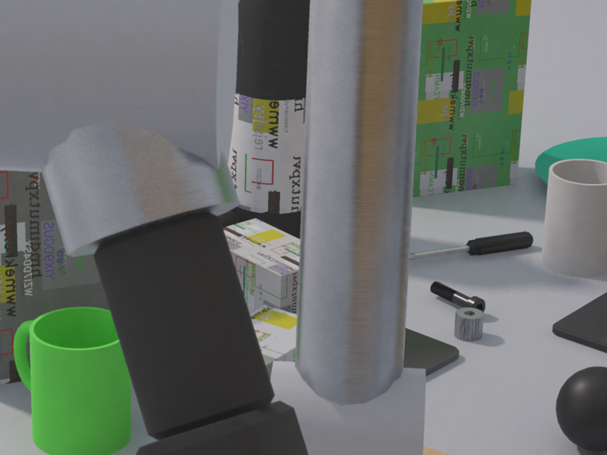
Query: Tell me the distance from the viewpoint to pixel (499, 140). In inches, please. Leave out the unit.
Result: 78.9
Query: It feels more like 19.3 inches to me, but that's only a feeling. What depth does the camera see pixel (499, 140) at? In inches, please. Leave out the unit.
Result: 78.9
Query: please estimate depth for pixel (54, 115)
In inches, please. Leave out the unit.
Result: 27.7
